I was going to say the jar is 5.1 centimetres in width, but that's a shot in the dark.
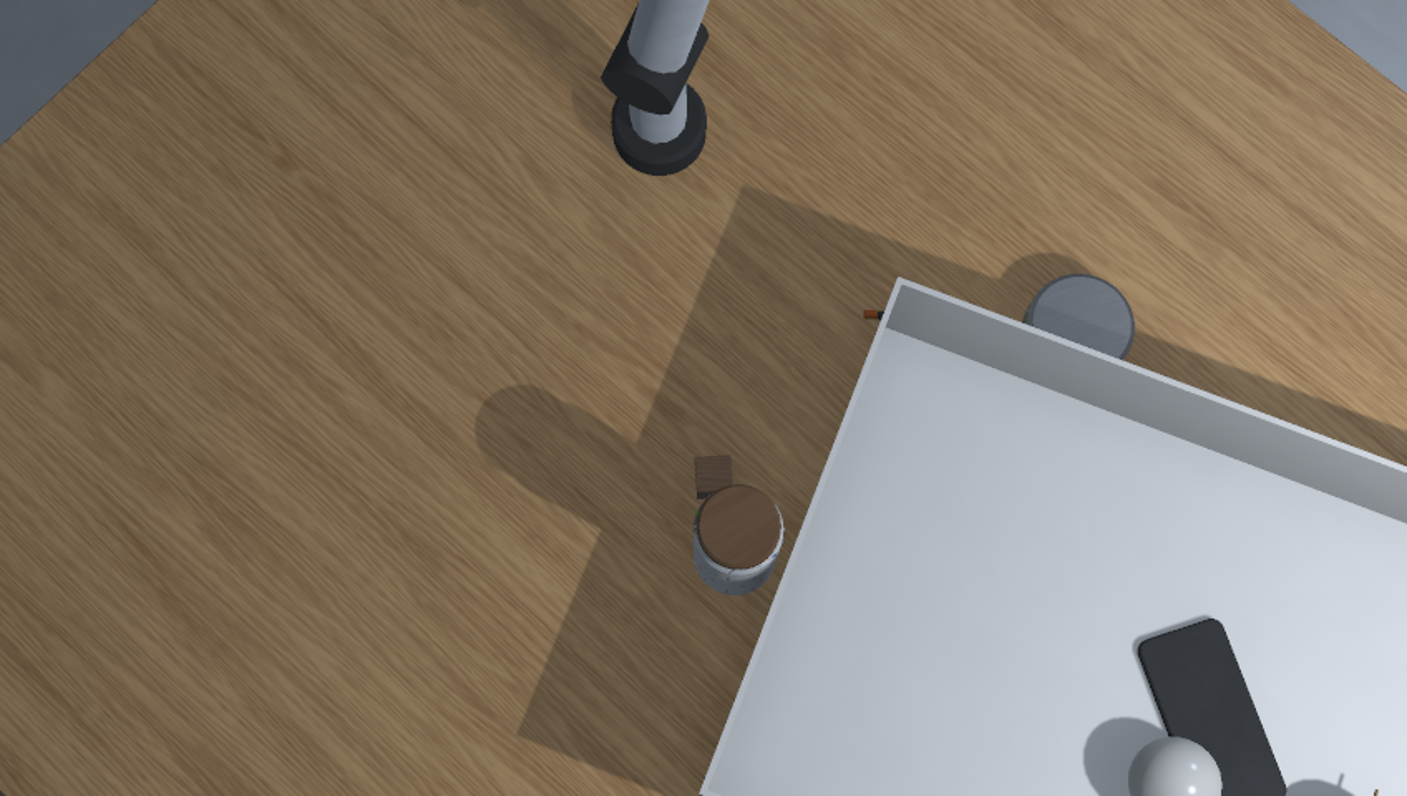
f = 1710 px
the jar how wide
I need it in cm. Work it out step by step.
Distance from the camera ≈ 119.1 cm
Edge pixels: (694, 539), (782, 539)
Apparent span = 782 - 694 = 88 px
Actual span = distance from the camera · apparent span / focal length = 119.1 · 88 / 1710 = 6.1 cm
